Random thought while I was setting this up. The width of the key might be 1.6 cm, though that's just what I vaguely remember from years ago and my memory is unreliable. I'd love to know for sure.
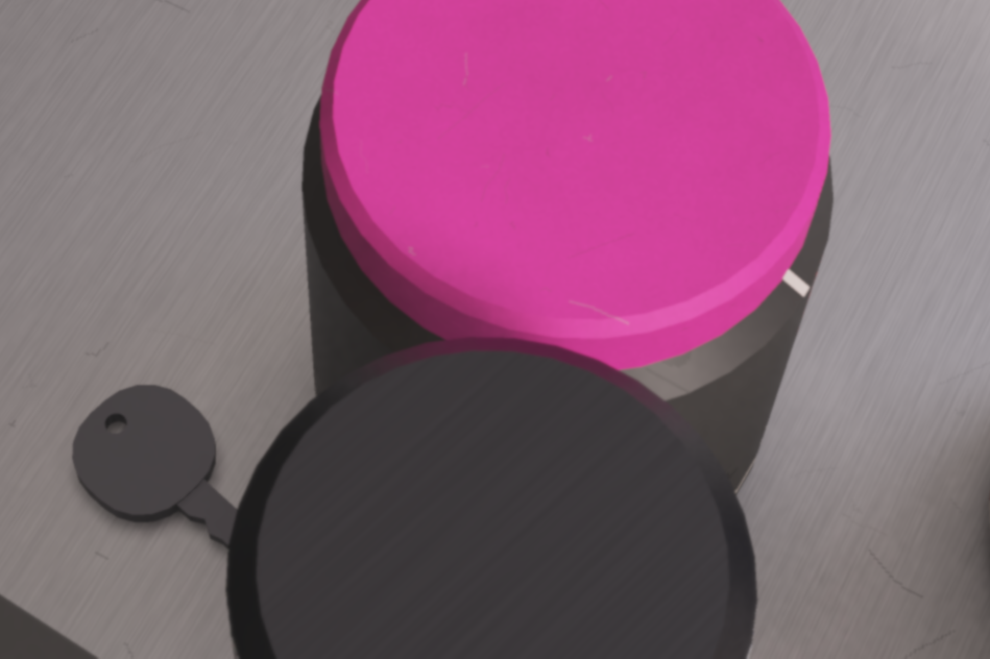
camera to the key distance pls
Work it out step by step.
Physical size ≈ 2.6 cm
Endpoints: (76, 434), (212, 472)
Size in pixels = √((212 − 76)² + (472 − 434)²) = 141 px
Focal length ≈ 2360 px
Depth = focal length × physical size ÷ size in pixels = 2360 × 2.6 ÷ 141 = 43.5 cm
